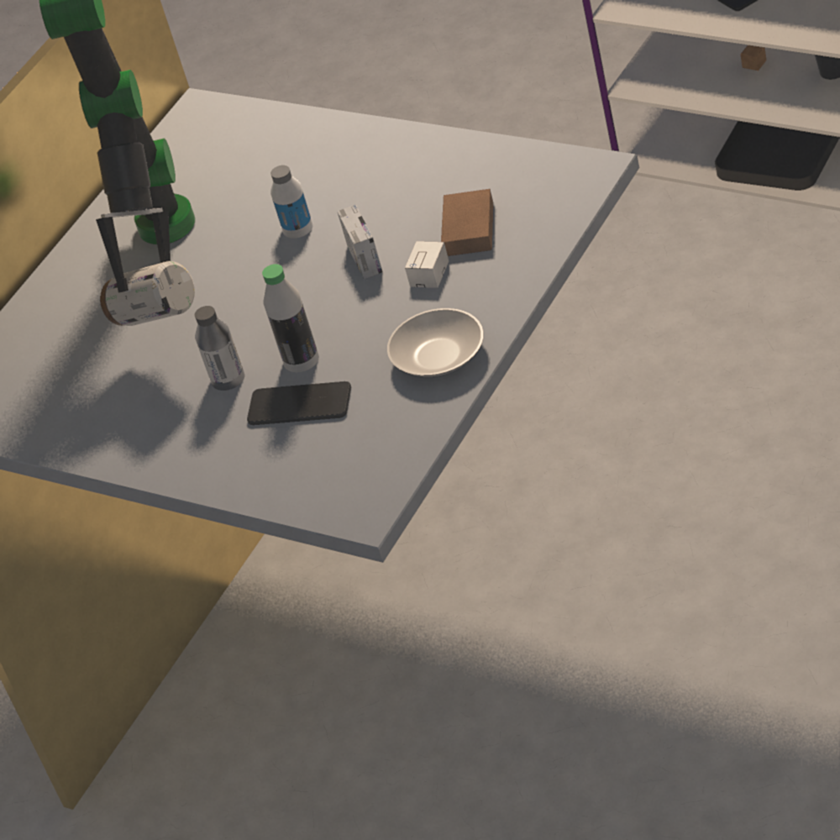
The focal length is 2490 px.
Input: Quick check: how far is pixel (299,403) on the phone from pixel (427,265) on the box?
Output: ~0.3 m
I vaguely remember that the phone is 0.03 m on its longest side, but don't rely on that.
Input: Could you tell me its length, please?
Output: ~0.15 m
